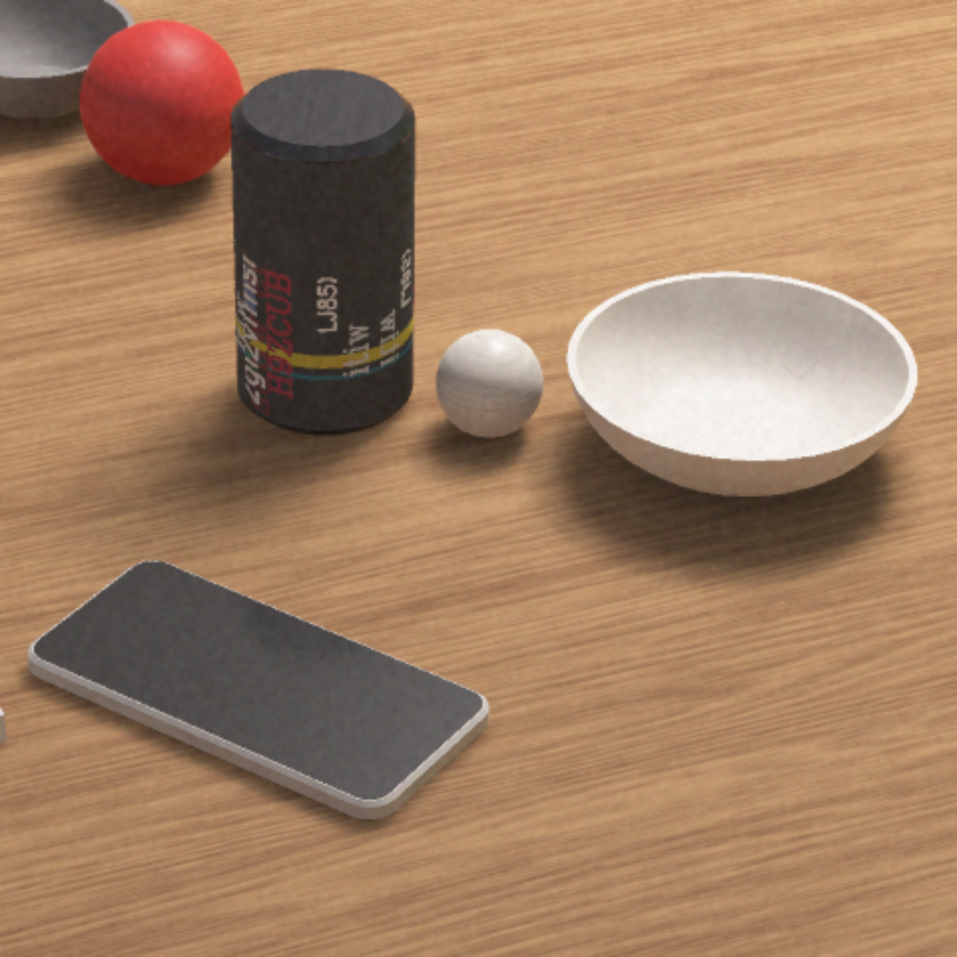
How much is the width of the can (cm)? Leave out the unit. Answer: 6
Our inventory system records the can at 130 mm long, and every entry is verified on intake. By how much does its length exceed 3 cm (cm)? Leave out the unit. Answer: 10
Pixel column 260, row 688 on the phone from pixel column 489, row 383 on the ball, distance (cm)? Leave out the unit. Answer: 17
